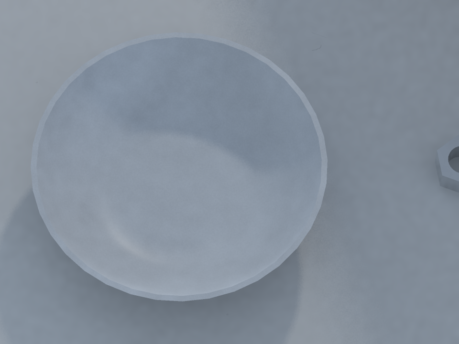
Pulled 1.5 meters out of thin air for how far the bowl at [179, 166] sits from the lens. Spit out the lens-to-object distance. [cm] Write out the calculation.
Actual size ≈ 15.3 cm
Edge pixels: (31, 158), (326, 174)
Size in pixels = √((326 − 31)² + (174 − 158)²) = 295 px
Focal length ≈ 2390 px
Depth = focal length × actual size / size in pixels = 2390 × 15.3 / 295 = 124.0 cm
